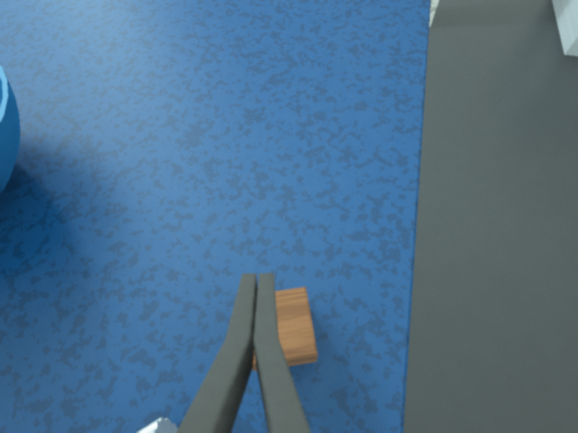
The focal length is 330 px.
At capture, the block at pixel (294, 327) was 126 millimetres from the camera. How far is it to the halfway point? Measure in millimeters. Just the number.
63

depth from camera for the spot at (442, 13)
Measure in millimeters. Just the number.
1123

